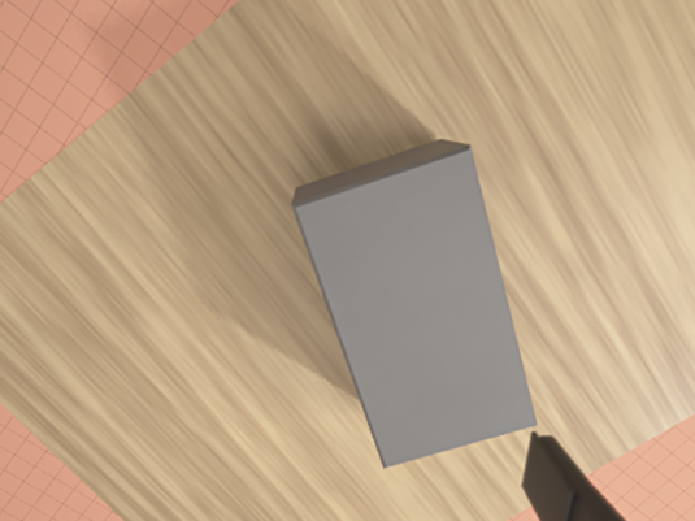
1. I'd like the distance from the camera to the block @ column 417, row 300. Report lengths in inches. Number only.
7.5
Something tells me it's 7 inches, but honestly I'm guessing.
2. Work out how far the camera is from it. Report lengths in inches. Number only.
7.5
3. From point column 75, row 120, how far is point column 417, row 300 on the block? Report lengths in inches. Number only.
6.1
